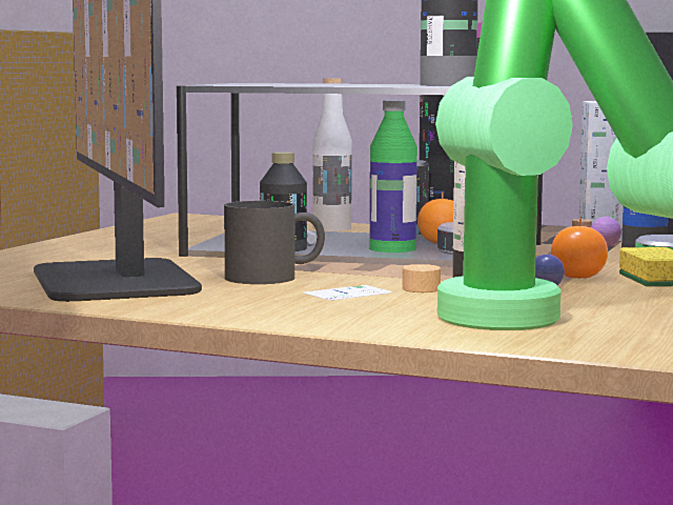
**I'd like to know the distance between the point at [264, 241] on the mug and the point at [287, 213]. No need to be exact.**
4 cm.

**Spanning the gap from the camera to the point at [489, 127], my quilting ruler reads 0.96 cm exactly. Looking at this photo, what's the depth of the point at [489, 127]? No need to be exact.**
Roughly 119 cm. The 0.96 cm figure must have the wrong number or unit.

